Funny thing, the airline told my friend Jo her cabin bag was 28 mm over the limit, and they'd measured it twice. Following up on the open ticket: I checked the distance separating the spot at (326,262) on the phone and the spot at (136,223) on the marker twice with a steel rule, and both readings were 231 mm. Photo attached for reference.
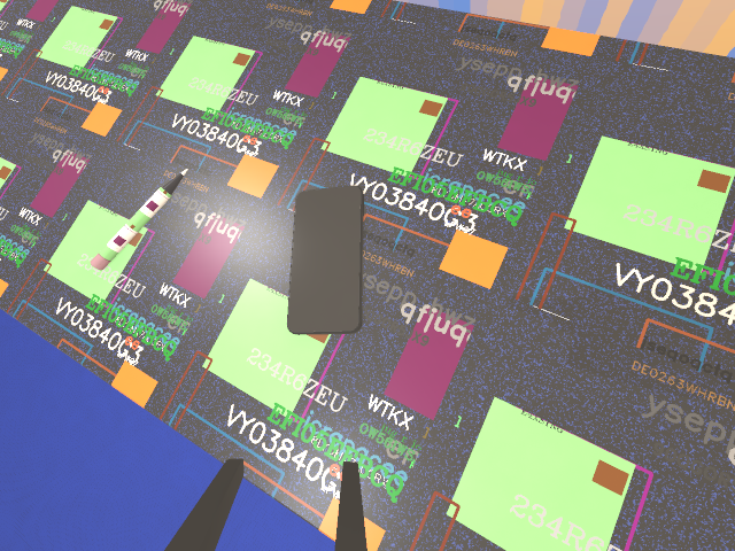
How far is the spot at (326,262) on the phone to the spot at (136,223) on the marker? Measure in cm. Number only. 23.1
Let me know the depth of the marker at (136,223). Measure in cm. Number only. 43.1
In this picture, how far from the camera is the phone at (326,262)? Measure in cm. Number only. 37.1
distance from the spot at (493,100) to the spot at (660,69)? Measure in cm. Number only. 14.9
